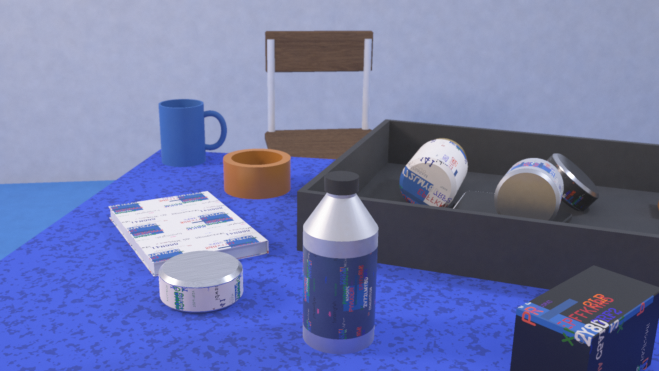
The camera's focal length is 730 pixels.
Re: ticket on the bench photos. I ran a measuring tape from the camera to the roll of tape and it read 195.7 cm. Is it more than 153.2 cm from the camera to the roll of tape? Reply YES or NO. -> YES
